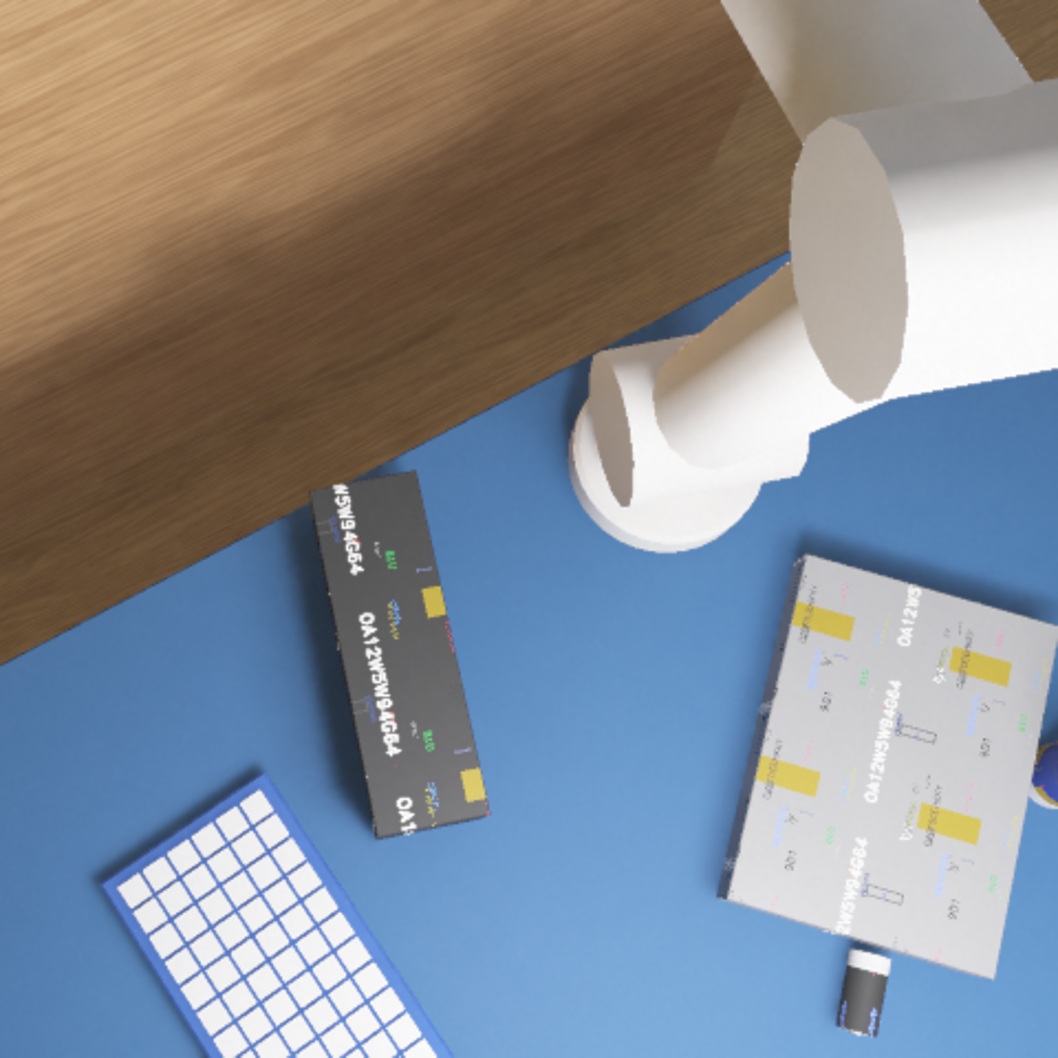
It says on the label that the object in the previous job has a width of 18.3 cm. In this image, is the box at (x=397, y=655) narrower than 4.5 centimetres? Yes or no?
No.
